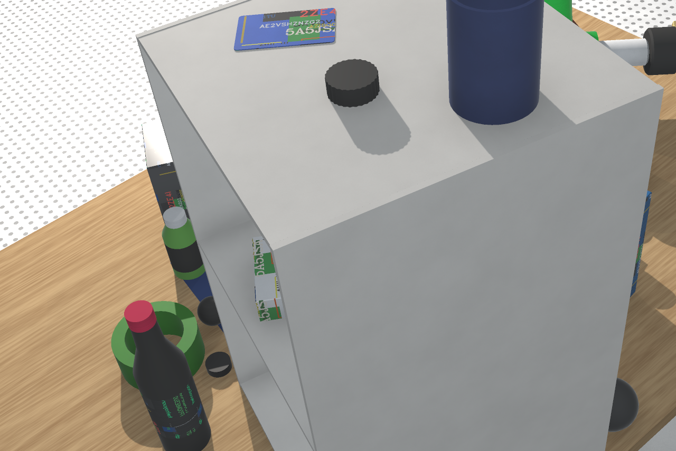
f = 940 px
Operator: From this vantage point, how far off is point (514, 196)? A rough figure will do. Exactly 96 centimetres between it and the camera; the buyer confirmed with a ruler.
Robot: 96 centimetres
